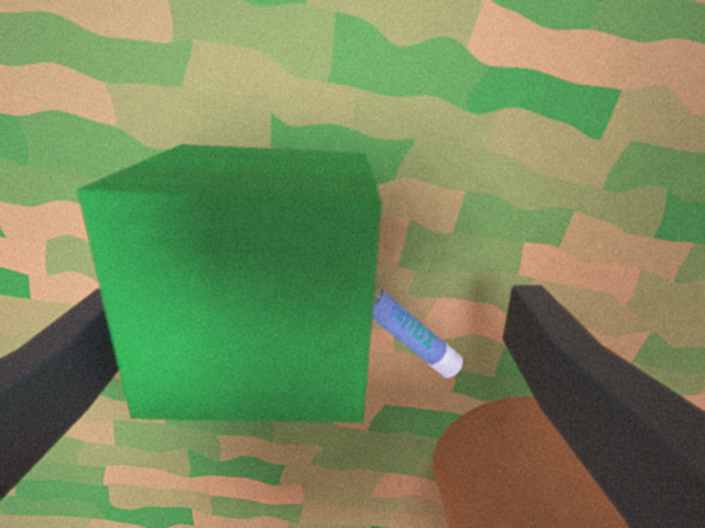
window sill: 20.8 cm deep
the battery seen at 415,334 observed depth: 14.5 cm
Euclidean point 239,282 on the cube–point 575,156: 11.2 cm
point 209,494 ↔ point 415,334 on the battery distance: 13.2 cm
